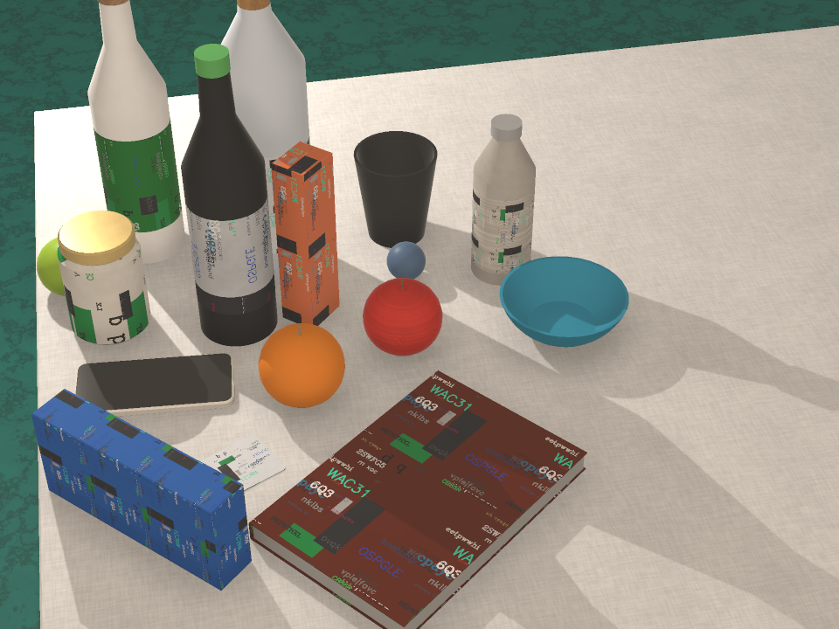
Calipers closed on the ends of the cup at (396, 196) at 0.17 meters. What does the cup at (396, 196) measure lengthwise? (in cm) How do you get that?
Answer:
Physical span ≈ 17.0 cm (your figure)
No estimate is needed, so the answer is 17.0 cm.
